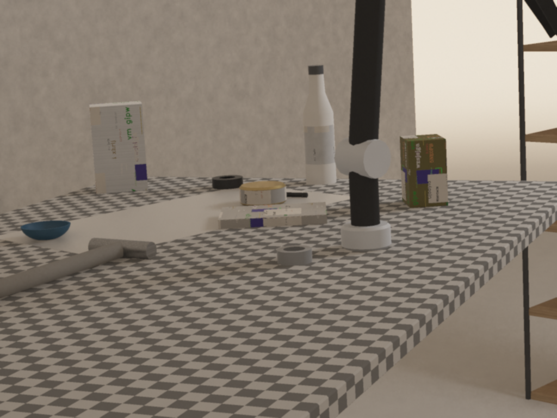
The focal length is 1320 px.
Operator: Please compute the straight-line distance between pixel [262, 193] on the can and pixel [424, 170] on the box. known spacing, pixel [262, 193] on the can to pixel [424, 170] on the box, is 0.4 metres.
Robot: 0.4 metres
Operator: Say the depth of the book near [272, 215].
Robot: 3 metres
